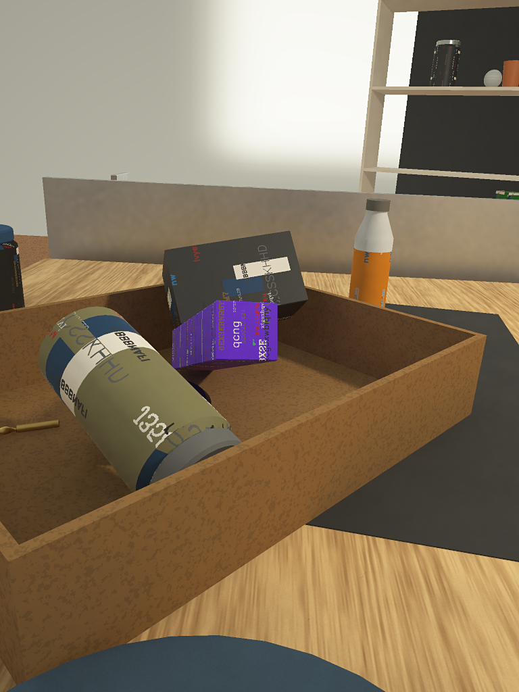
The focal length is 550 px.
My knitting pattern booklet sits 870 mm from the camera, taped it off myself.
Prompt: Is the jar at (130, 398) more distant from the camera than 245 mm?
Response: yes

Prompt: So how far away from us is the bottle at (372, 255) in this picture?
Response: 704 mm

